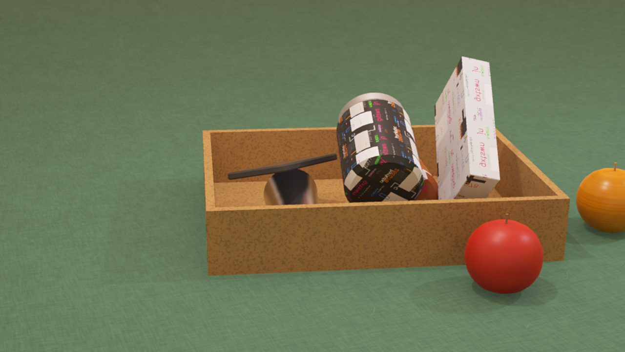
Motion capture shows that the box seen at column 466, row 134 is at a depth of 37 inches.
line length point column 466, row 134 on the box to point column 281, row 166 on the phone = 7.3 inches
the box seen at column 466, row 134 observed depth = 37 inches
